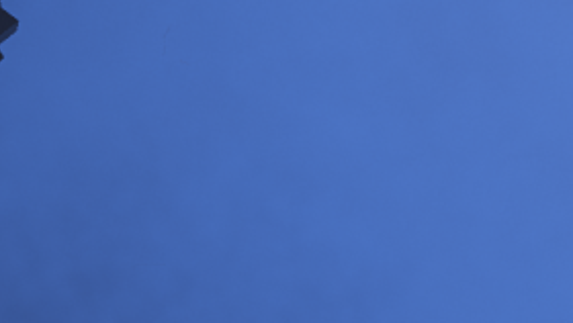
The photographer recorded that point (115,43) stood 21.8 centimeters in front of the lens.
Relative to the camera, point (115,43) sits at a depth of 21.8 centimeters.
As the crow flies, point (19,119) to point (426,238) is 11 centimeters.
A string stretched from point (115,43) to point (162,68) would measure 1.3 centimeters.
